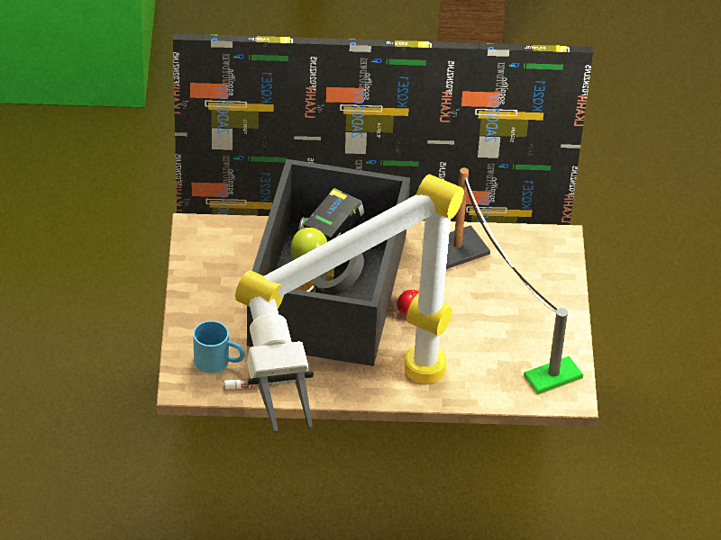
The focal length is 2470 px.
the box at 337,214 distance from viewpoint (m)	5.03
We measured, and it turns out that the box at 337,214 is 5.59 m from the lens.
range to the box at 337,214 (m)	5.59
